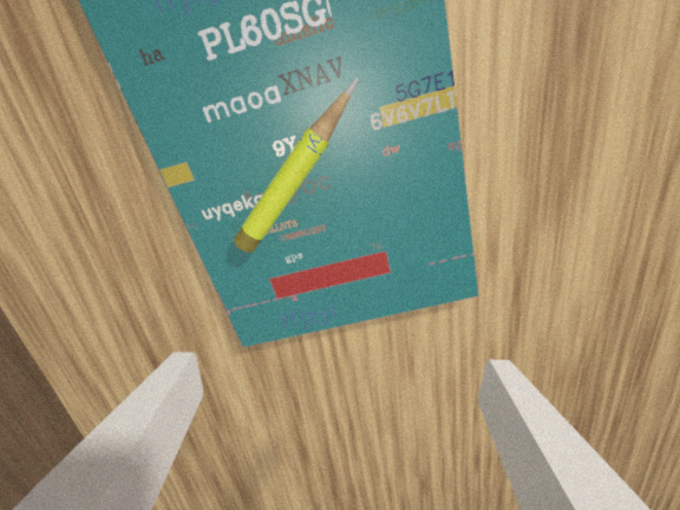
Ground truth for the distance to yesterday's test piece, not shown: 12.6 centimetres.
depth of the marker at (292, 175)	15.7 centimetres.
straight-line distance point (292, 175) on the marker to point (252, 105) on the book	3.5 centimetres.
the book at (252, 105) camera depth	15.7 centimetres.
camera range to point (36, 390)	121.7 centimetres.
